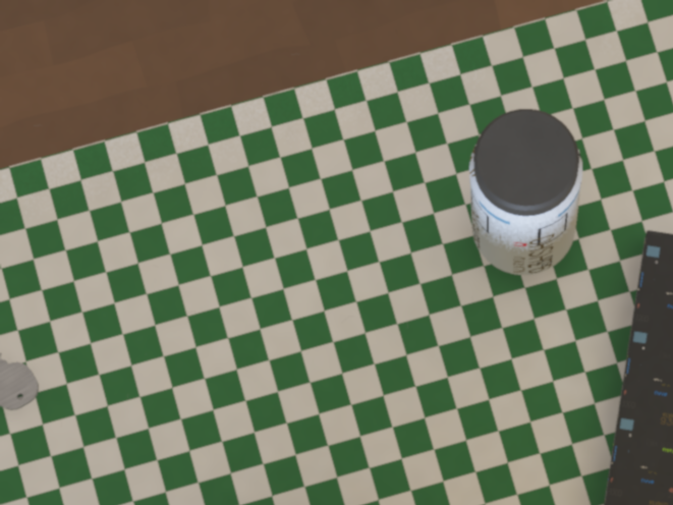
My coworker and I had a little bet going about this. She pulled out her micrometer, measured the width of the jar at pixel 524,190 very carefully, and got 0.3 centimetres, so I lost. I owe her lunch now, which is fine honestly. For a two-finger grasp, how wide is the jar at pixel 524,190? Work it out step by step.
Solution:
0.3 centimetres can't be right, so I'll go by the picture.
Distance ≈ 119.9 cm
Edge pixels: (470, 191), (579, 191)
Span in the image = 579 - 470 = 109 px
Focal length ≈ 2130 px
Real span = distance · span in the image / focal length = 119.9 · 109 / 2130 = 6.1 cm
